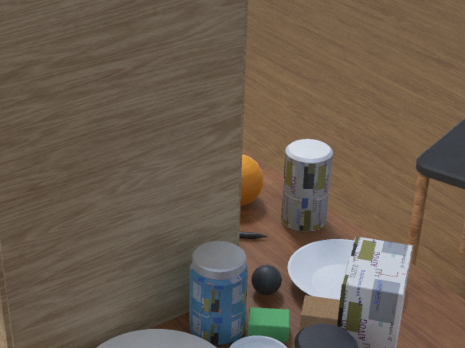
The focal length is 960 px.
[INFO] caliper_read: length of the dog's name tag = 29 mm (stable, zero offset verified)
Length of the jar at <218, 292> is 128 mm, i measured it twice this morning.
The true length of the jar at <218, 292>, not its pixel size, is 128 mm.
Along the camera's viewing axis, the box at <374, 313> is 1013 mm out.
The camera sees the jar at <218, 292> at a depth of 1128 mm.
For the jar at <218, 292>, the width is 68 mm.
